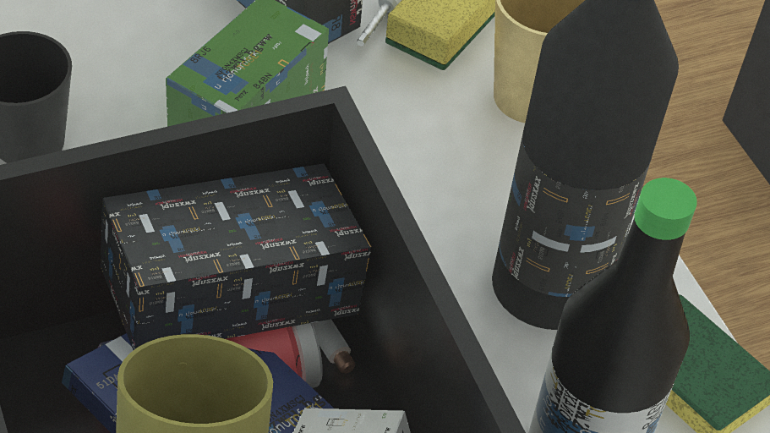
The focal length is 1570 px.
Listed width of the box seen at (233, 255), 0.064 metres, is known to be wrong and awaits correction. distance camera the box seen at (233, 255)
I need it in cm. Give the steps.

Actual size ≈ 10.8 cm
Edges: (224, 179), (248, 334)
Apparent size = √((248 - 224)² + (334 - 179)²) = 157 px
Depth = focal length × actual size / apparent size = 1570 × 10.8 / 157 = 108.0 cm
